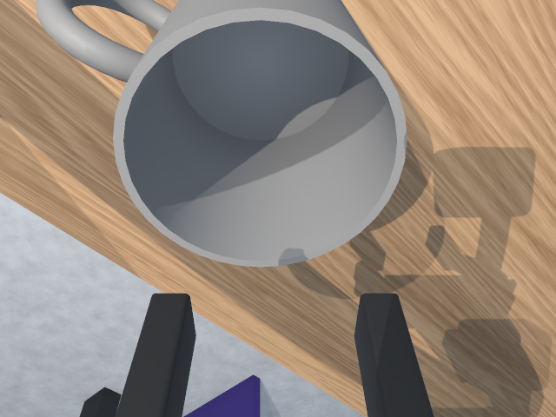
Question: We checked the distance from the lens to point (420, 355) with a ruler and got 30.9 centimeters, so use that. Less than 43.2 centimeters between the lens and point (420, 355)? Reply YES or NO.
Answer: YES.

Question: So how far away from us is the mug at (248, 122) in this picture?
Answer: 20 centimeters.

